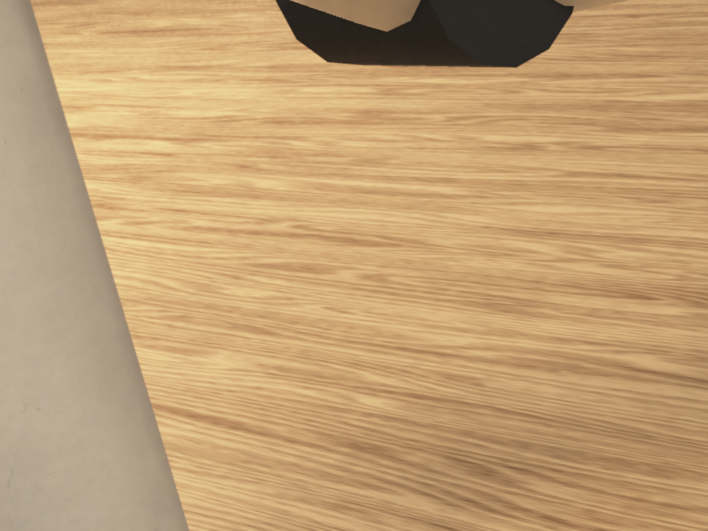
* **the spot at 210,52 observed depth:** 1.941 metres
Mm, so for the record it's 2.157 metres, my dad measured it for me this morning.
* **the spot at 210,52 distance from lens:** 2.157 metres
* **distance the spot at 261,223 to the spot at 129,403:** 1.075 metres
